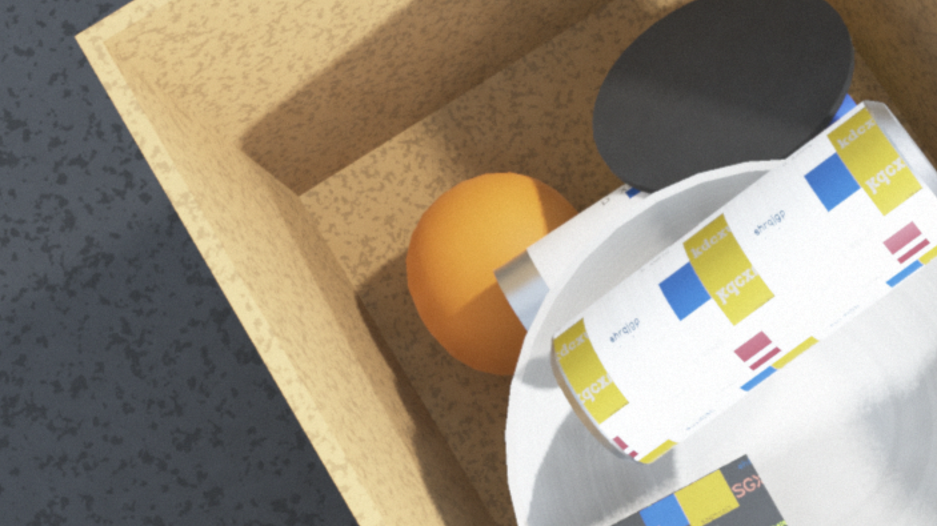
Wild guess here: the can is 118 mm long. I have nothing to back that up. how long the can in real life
My estimate is 134 mm.
